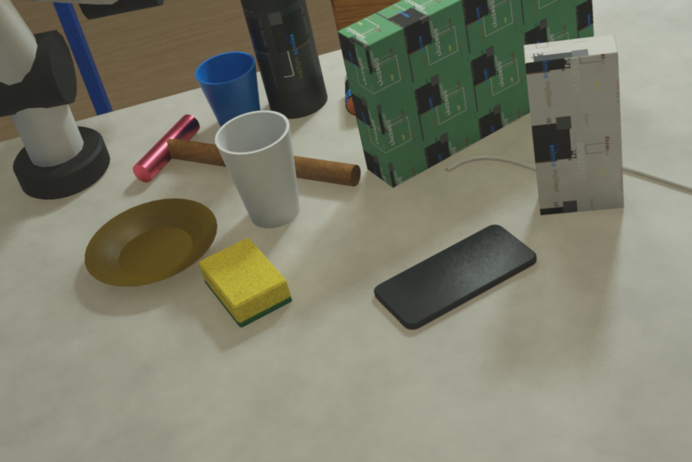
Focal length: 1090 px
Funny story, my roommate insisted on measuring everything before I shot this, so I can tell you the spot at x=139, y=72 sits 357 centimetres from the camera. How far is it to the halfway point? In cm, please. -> 178.5
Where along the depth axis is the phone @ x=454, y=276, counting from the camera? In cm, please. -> 106.9
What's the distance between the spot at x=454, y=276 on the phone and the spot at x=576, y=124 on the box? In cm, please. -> 18.9
